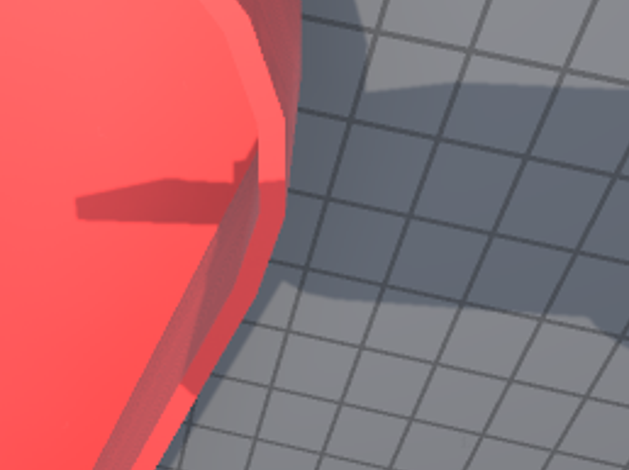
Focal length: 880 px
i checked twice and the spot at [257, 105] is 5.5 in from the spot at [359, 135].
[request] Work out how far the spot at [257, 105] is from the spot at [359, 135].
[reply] I get 5.5 in.
